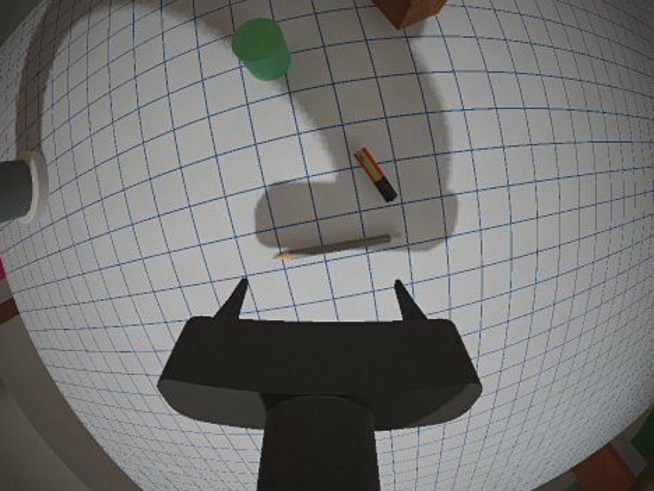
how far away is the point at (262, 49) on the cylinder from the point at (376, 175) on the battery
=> 11.9 cm
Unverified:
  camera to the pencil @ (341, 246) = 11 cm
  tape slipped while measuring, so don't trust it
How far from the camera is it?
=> 21.6 cm
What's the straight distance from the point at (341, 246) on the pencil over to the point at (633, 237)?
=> 40.2 cm
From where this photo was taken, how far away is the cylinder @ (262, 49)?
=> 14.7 cm
